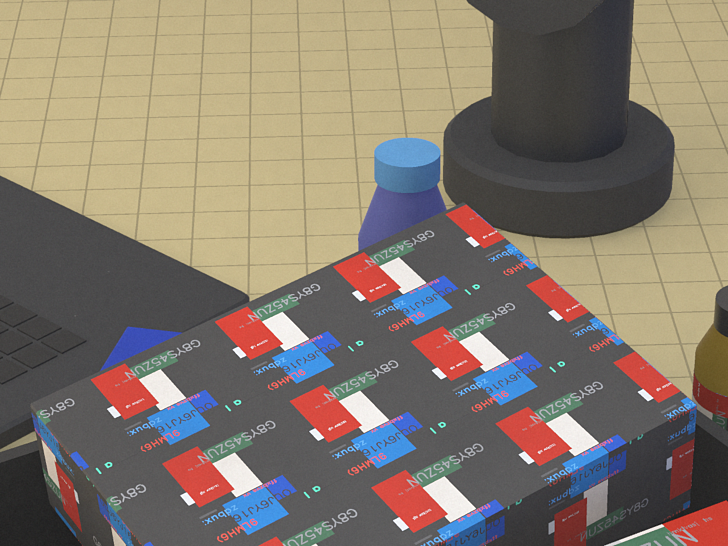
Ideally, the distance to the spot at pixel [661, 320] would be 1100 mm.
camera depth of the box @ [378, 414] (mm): 875
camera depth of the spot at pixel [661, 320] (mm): 1161
